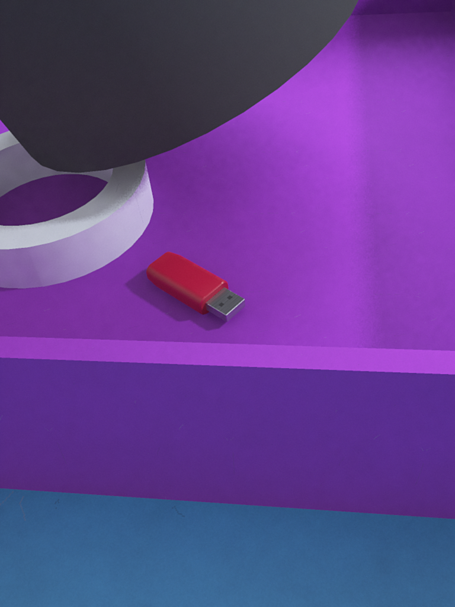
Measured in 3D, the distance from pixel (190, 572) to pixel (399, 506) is 7 cm.
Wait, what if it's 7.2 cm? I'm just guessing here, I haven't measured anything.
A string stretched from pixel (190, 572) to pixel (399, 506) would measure 7 cm.
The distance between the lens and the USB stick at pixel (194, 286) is 27.4 cm.
